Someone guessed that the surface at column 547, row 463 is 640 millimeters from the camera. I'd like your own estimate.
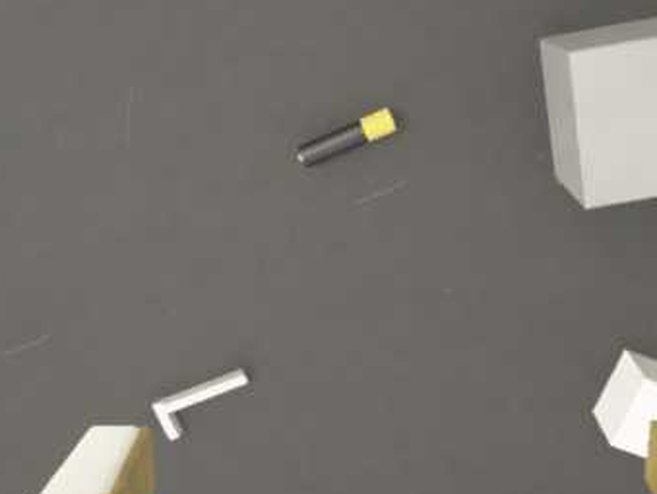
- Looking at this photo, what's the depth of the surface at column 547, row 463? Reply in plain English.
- I'd estimate 487 millimeters.
